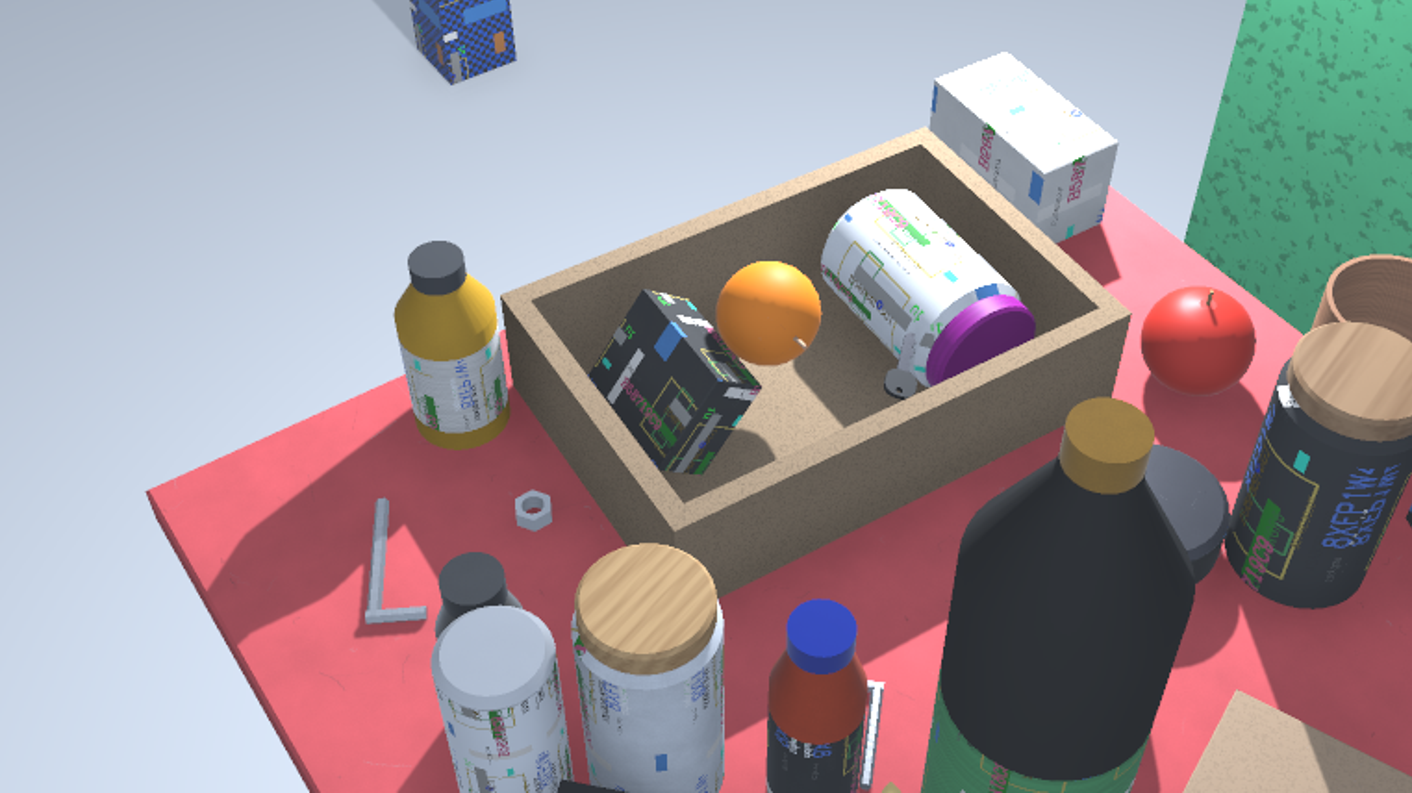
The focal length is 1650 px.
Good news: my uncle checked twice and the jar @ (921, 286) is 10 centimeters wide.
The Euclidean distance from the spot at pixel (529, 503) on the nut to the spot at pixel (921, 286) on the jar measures 34.2 centimeters.
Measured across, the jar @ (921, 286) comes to 10 centimeters.
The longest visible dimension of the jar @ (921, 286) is 16.8 centimeters.
